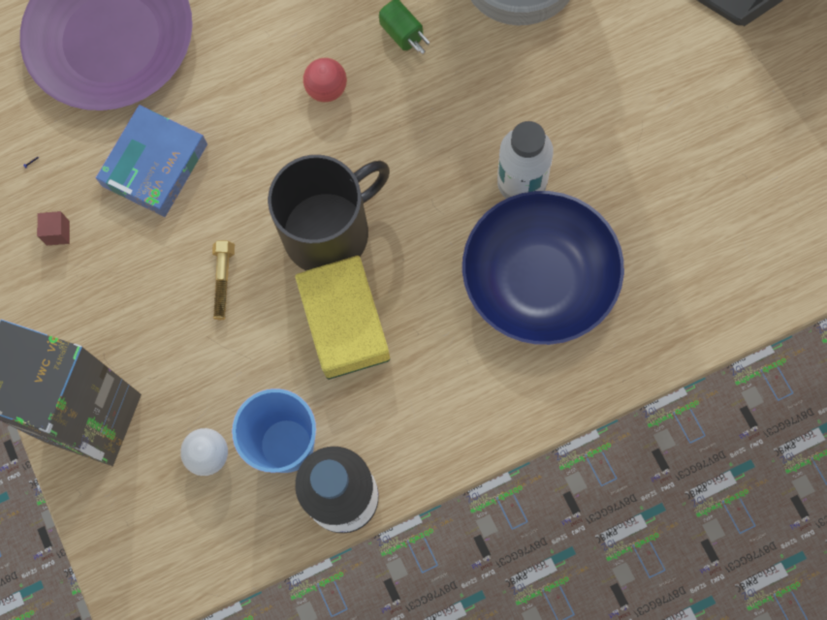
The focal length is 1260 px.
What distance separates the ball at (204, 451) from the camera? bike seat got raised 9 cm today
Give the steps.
Actual size ≈ 4.1 cm
Edge pixels: (187, 468), (220, 435)
Size in the image = sqrt((220 - 187)^2 + (468 - 435)^2) = 47 px
Distance from the camera = focal length * actual size / size in the image = 1260 * 4.1 / 47 = 109.9 cm
